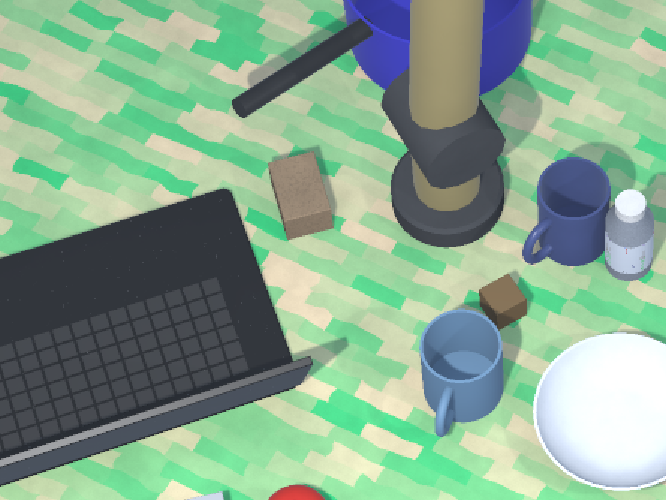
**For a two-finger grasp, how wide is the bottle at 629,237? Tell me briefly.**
That'd be about 0.05 metres.

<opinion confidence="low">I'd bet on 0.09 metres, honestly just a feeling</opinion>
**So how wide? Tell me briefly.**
Around 0.05 metres across.

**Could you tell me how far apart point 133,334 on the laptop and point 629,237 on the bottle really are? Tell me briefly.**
My estimate is 0.5 metres.

